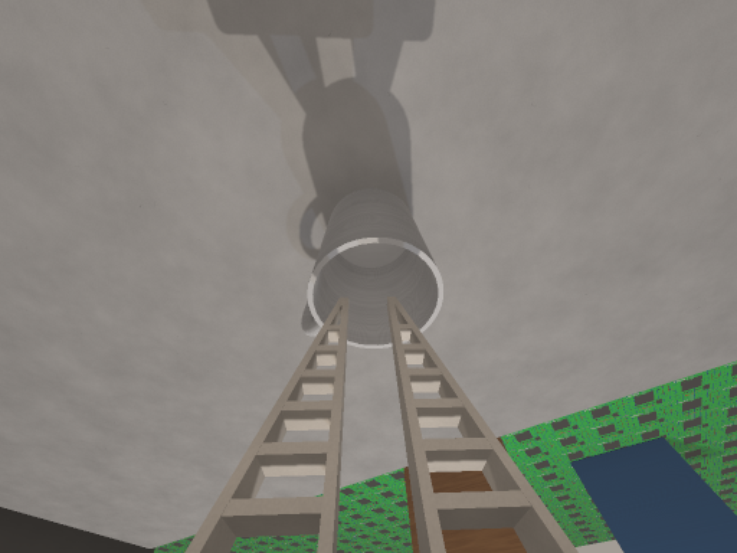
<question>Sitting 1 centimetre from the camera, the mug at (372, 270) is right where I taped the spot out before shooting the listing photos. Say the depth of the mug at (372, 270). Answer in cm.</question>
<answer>Roughly 24.8 centimetres. The 1 centimetre figure must have the wrong number or unit.</answer>
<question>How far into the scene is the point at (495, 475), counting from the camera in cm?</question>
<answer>Roughly 7.8 centimetres.</answer>
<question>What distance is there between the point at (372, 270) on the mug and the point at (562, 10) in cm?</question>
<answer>Estimated: 21.4 centimetres.</answer>
